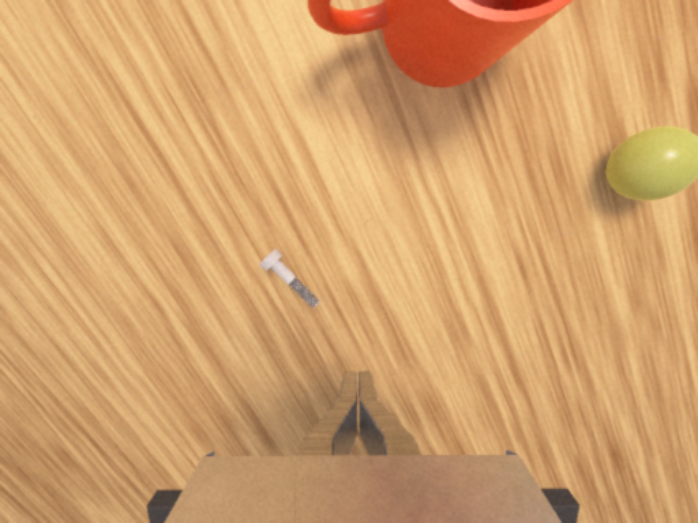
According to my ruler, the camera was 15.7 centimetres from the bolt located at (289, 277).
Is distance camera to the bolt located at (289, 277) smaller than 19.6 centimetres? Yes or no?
yes
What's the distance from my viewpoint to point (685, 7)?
Depth: 12.8 centimetres.
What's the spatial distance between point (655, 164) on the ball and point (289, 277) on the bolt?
I get 16.1 centimetres.
